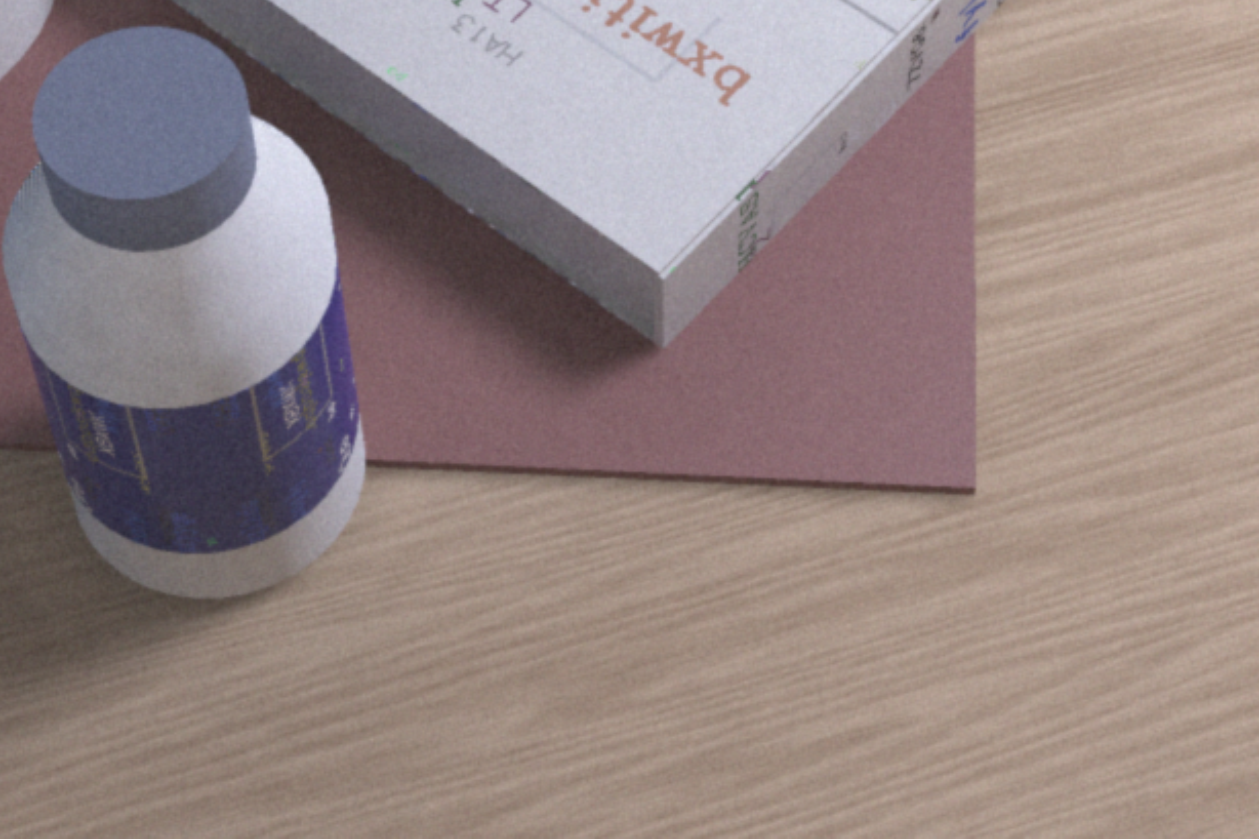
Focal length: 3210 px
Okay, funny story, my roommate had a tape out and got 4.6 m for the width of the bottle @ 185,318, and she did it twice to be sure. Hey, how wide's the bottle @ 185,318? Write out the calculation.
4.6 m can't be right, so I'll go by the picture.
Depth ≈ 47.2 cm
Endpoints: (24, 338), (340, 285)
Apparent size = √((340 − 24)² + (338 − 285)²) = 320 px
Actual size = depth × apparent size ÷ focal length = 47.2 × 320 ÷ 3210 = 4.7 cm
